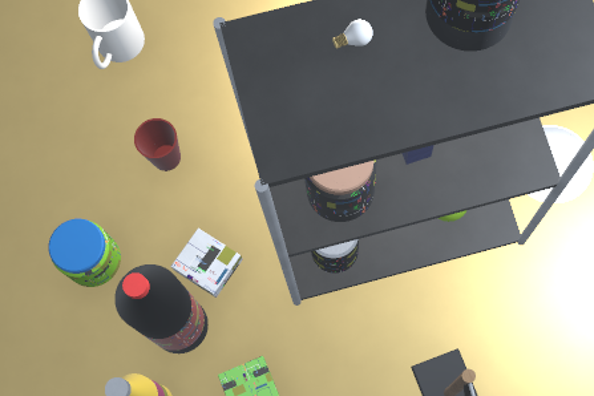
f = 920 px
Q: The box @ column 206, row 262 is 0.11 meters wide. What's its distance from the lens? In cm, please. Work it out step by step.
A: Actual size: about 11.0 cm (given)
Edge pixels: (185, 247), (229, 277)
Apparent size = sqrt((229 - 185)^2 + (277 - 247)^2) = 53 px
Distance from the camera = focal length * actual size / apparent size = 920 * 11.0 / 53 = 190.9 cm
